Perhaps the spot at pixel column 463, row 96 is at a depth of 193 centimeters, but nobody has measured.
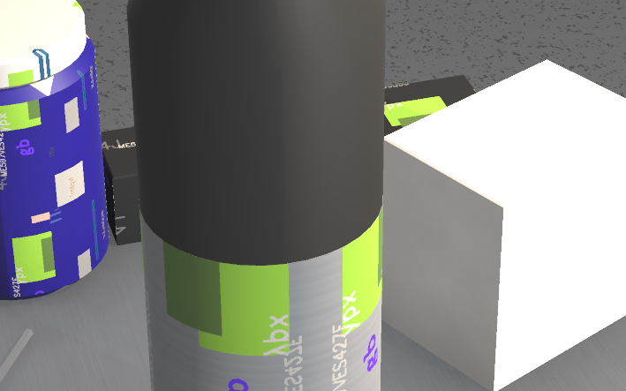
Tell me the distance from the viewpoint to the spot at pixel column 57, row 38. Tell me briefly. The distance from the camera to the spot at pixel column 57, row 38 is 87.7 centimeters.
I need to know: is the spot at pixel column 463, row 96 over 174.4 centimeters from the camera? no
